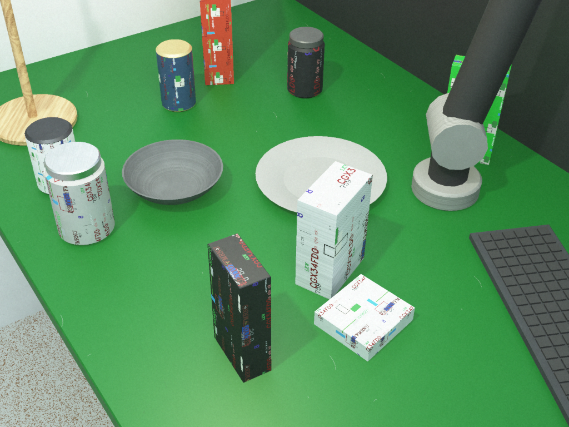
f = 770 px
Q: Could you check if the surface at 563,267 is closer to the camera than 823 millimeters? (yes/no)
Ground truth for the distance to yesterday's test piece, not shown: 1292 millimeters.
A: no
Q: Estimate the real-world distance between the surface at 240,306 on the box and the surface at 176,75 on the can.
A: 647 millimeters
